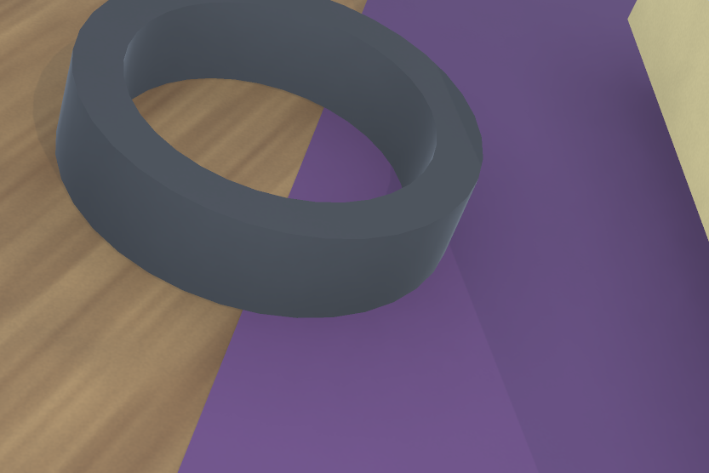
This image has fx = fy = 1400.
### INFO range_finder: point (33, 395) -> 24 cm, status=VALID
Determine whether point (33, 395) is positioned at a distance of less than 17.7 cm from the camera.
no

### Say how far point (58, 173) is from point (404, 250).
7.3 cm

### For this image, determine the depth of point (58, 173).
28.5 cm

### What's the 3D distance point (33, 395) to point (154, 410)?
2.1 cm

